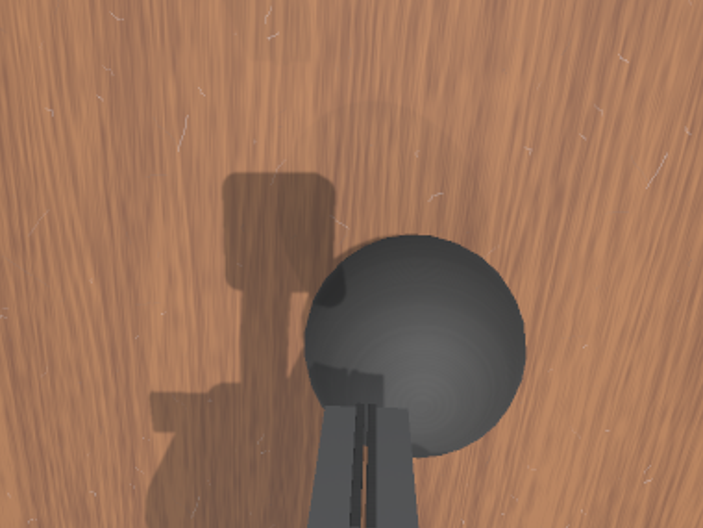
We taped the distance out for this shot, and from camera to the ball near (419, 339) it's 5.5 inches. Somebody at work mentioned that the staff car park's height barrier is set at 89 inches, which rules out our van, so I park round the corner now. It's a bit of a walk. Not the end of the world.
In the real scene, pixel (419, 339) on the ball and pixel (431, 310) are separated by 0.3 inches, point to point.
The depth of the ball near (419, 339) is 5.5 inches.
